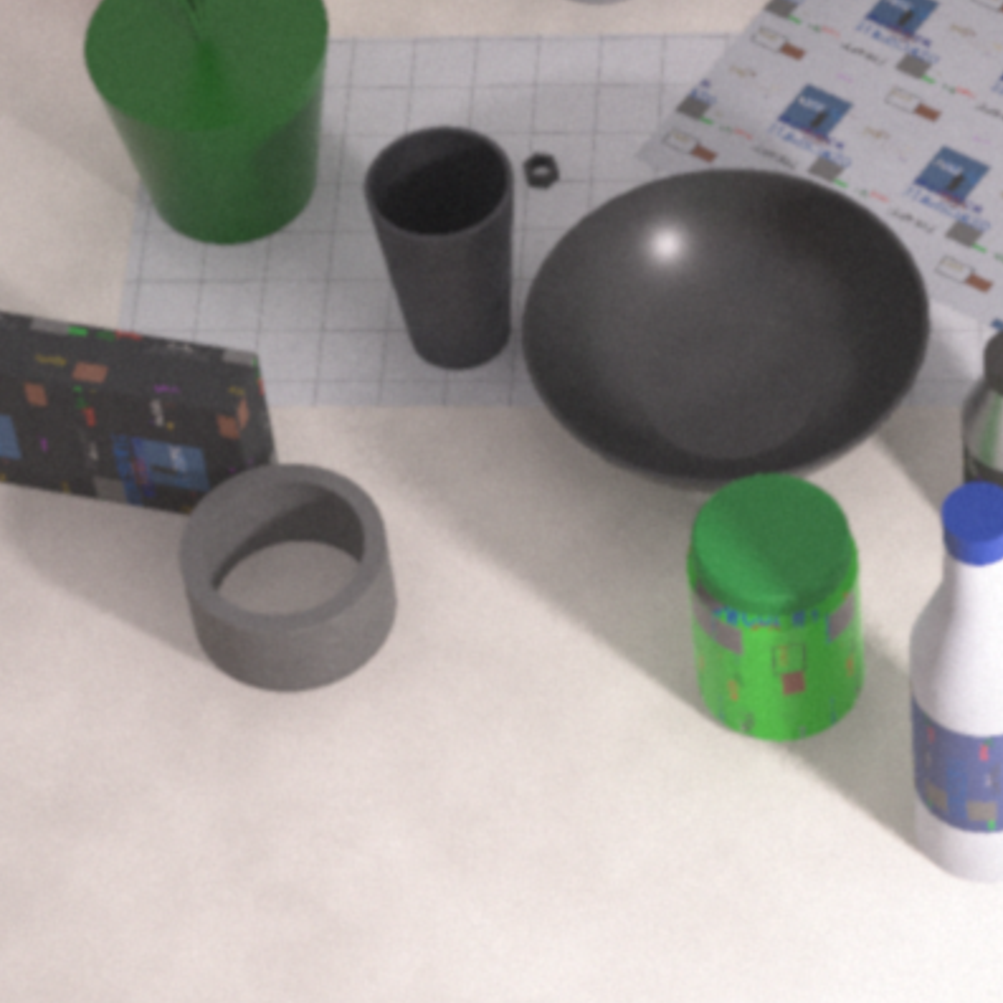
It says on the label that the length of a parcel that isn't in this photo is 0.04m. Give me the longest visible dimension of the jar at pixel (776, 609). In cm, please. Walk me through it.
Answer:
Depth ≈ 219.3 cm
Edges: (768, 474), (781, 740)
Size in the image = √((781 − 768)² + (740 − 474)²) = 266 px
Focal length ≈ 4980 px
Actual size = depth × size in the image ÷ focal length = 219.3 × 266 ÷ 4980 = 11.7 cm
